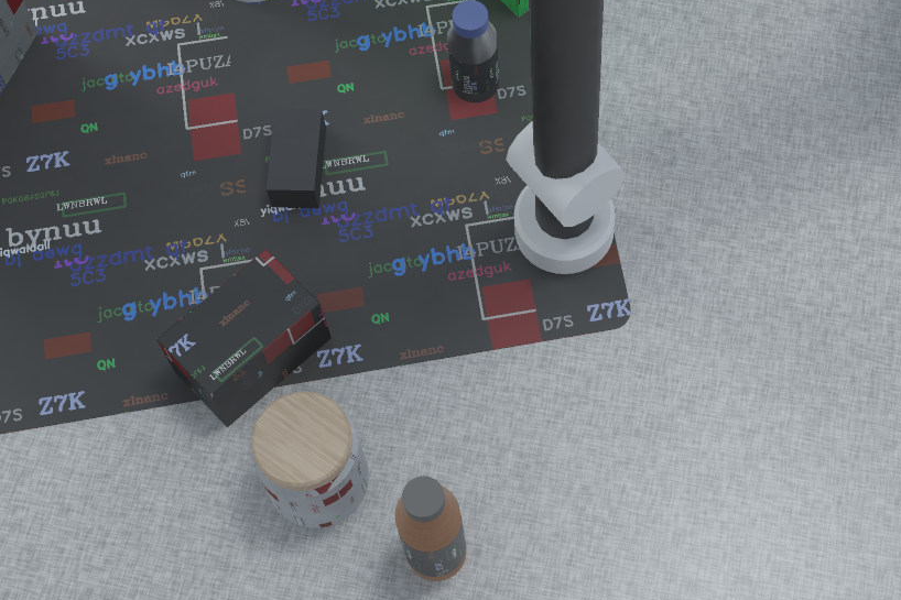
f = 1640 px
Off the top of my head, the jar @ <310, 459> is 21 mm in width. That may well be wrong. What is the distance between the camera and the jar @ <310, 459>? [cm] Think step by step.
Actual size ≈ 7.9 cm
Edges: (262, 483), (357, 436)
Apparent size = sqrt((357 - 262)^2 + (483 - 436)^2) = 106 px
Distance = focal length * actual size / apparent size = 1640 * 7.9 / 106 = 122.2 cm
